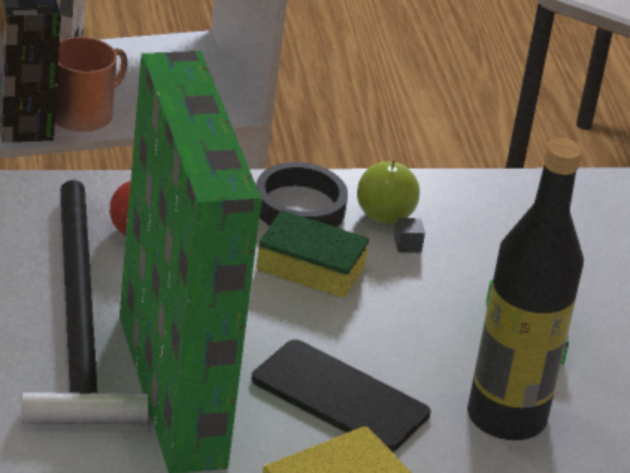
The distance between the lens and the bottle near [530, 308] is 2.1m.
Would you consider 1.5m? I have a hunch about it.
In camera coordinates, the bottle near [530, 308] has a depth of 2.1m.
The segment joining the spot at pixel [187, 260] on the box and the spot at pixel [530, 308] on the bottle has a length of 0.3m.
